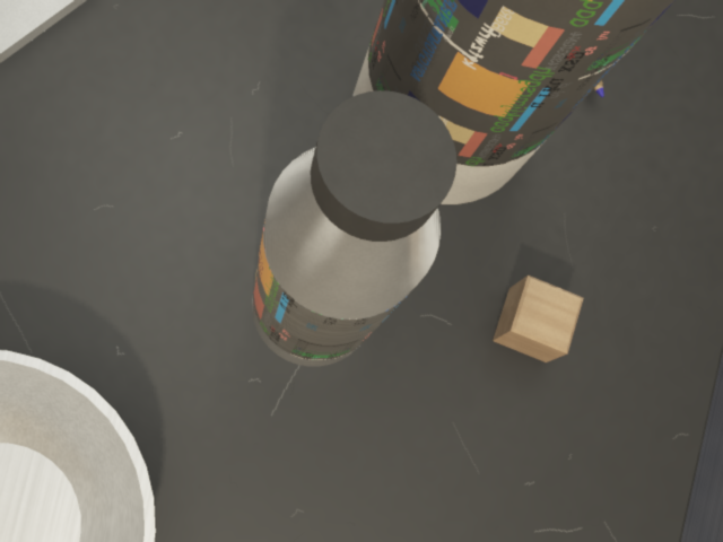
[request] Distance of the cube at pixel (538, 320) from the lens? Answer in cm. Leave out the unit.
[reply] 29.7
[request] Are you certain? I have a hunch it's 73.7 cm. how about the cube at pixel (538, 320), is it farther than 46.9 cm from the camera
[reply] no
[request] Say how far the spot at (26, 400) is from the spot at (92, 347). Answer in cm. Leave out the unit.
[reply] 3.2
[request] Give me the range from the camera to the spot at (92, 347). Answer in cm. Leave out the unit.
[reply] 29
